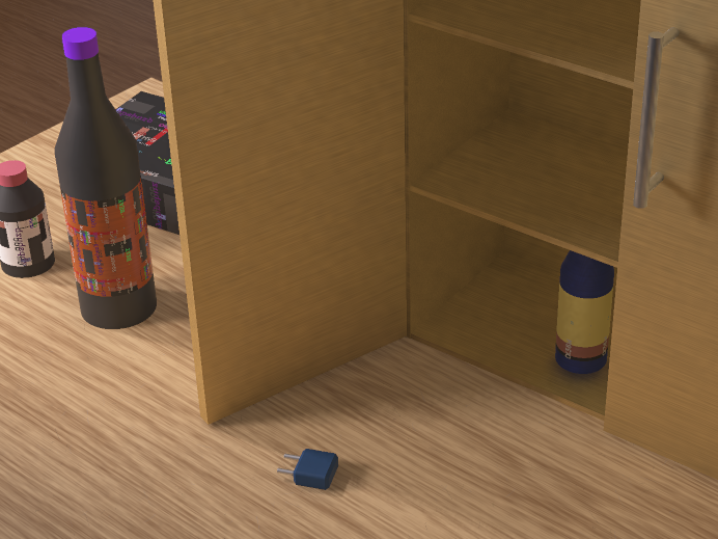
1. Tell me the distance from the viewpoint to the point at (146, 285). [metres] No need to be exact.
Approximately 1.5 m.
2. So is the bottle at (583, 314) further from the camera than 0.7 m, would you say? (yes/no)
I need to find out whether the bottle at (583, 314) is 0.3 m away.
Yes.
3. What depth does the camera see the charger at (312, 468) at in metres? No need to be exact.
Approximately 1.3 m.
